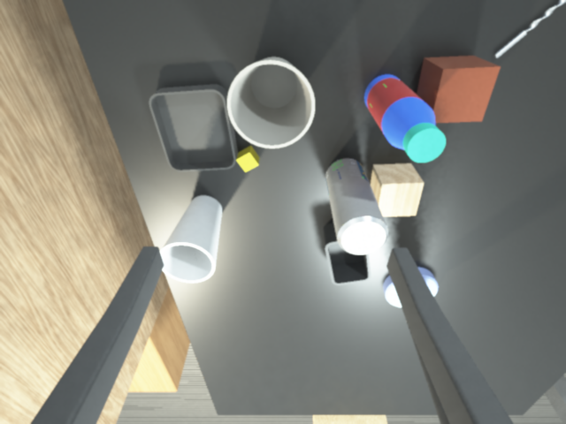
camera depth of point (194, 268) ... 41.4 cm
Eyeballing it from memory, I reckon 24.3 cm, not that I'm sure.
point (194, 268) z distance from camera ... 41.4 cm
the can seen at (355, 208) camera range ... 32.6 cm
